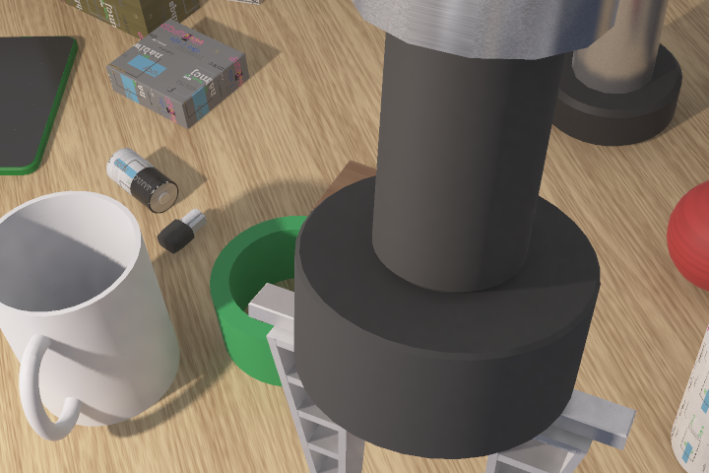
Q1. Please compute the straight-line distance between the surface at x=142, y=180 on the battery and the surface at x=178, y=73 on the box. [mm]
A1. 114 millimetres

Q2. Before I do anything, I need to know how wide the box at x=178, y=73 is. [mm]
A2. 85 millimetres

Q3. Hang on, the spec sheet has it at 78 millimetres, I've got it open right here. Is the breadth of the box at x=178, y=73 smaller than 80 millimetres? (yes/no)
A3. yes

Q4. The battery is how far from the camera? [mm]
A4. 653 millimetres

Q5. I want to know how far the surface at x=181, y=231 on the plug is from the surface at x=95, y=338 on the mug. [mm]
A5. 145 millimetres

